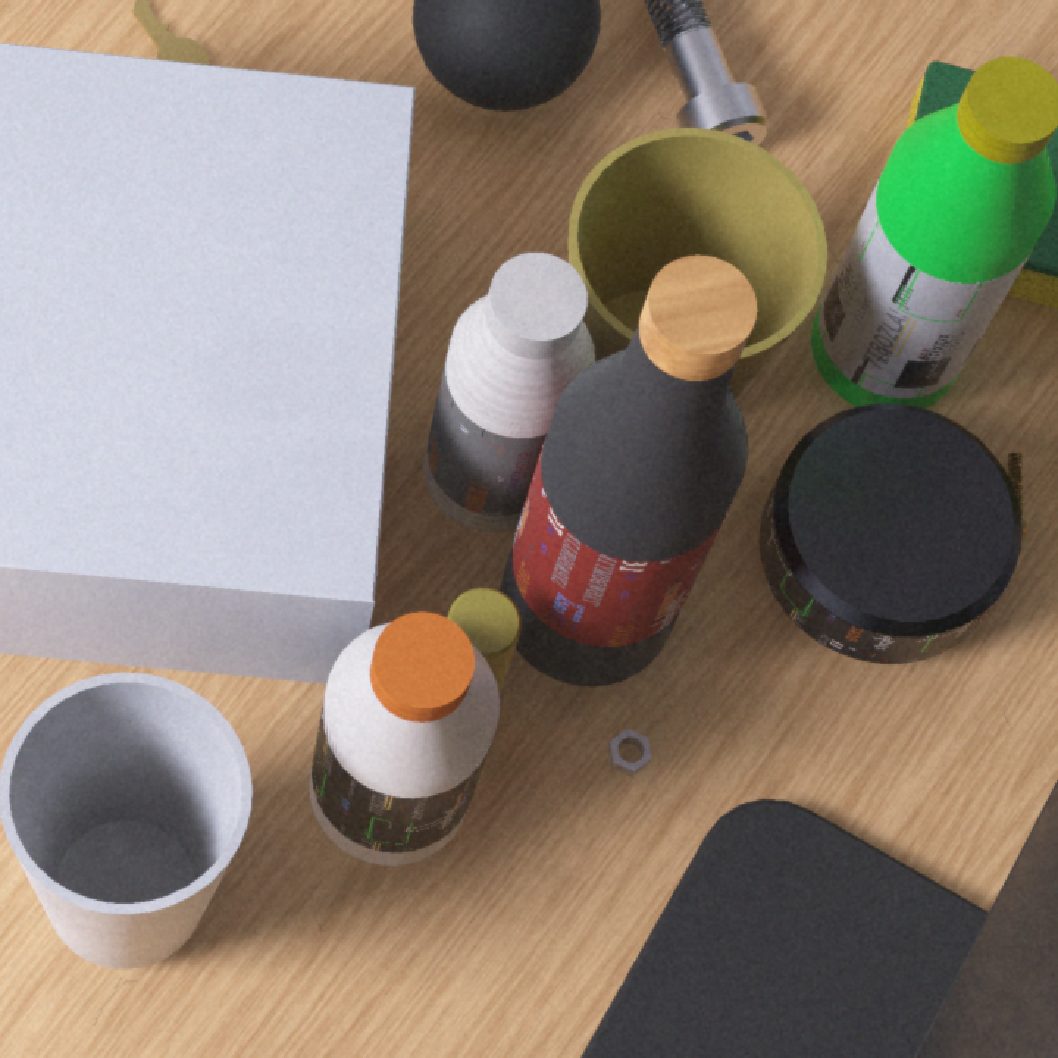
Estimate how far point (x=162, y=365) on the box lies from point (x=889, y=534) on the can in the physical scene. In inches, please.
9.8 in
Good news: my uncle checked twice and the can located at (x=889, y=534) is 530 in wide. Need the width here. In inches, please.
I think there's been a mix-up: it looks like 3.3 in, not 530 in.
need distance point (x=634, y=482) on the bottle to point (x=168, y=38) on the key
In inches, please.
12.3 in
